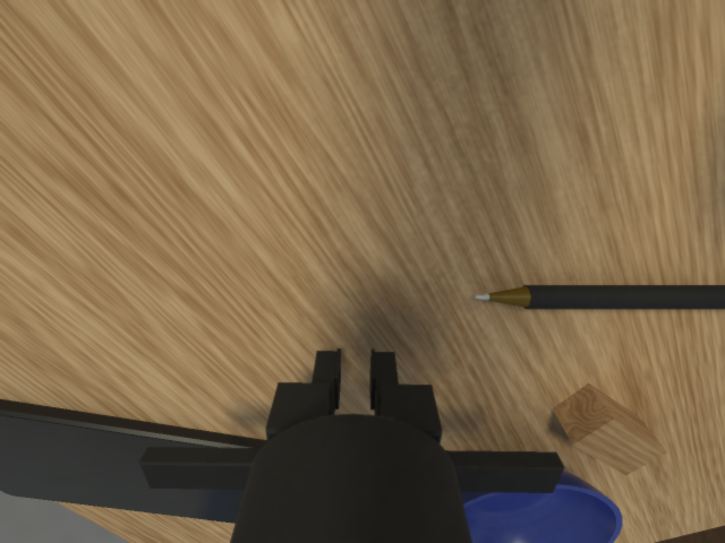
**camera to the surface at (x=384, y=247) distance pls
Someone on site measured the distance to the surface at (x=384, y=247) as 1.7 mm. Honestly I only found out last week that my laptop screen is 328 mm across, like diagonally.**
It looks closer to 139 mm, so I'd double-check that 1.7 mm.

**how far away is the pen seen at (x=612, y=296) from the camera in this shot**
~140 mm

